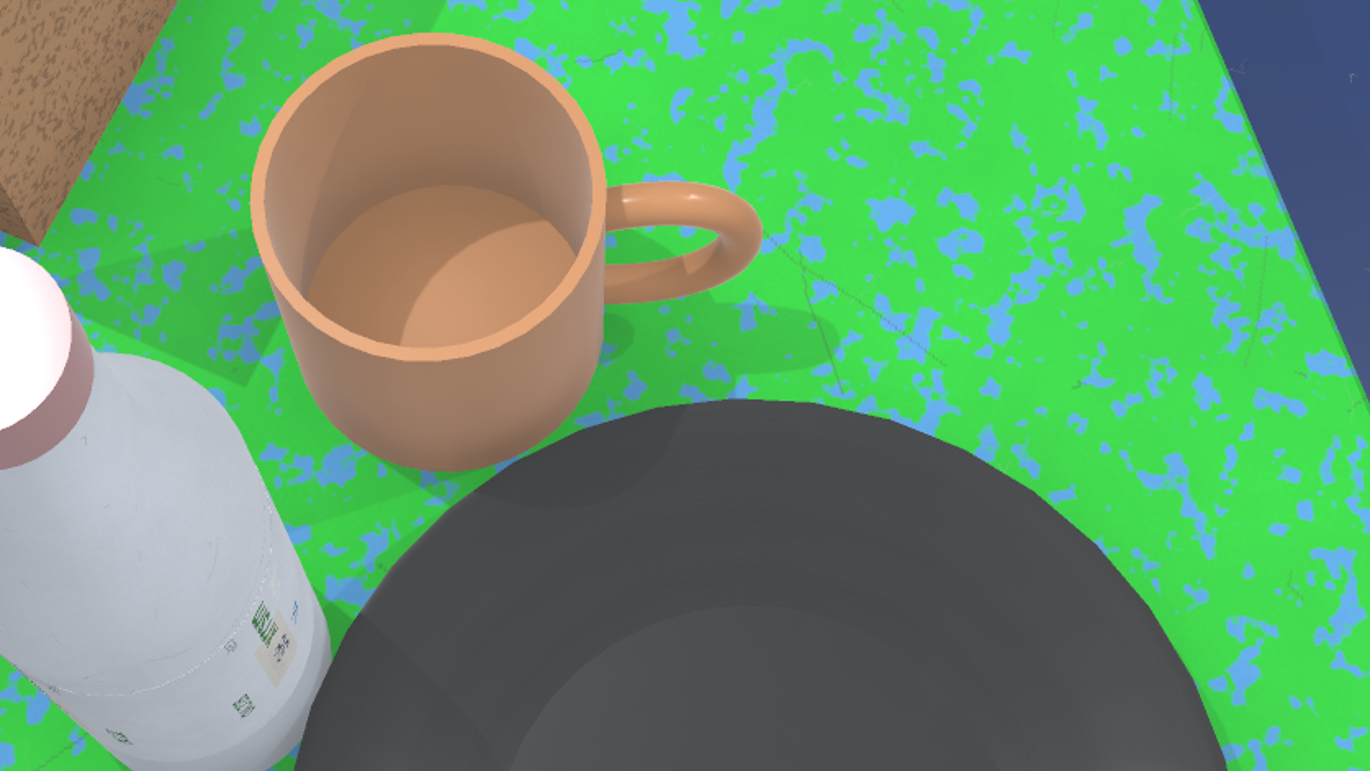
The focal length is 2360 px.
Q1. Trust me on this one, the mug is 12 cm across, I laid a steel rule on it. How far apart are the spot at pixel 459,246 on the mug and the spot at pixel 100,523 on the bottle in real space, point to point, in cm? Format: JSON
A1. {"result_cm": 29}

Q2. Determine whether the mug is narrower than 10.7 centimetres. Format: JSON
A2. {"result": false}

